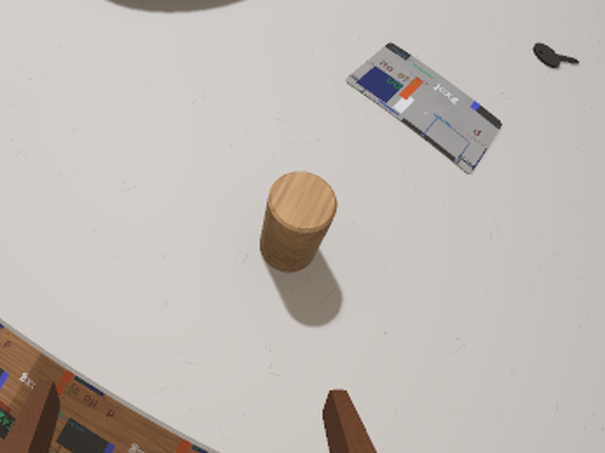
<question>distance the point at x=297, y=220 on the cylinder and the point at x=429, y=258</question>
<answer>Around 81 millimeters.</answer>
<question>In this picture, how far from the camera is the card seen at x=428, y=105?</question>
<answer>243 millimeters from the camera.</answer>
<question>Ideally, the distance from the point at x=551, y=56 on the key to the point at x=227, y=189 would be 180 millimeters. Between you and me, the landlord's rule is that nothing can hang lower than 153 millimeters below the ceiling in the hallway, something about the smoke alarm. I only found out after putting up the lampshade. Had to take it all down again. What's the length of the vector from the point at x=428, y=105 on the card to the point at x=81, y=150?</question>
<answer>~189 millimeters</answer>
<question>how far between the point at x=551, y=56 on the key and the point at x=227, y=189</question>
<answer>About 274 millimeters apart.</answer>
